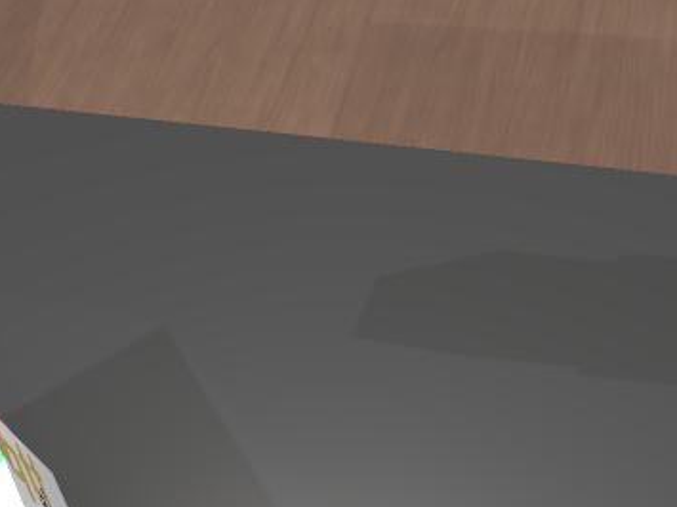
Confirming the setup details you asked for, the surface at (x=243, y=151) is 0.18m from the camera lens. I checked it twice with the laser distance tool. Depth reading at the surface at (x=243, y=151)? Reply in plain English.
You said it's 0.18m.
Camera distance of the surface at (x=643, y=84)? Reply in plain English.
The depth is 0.916m.
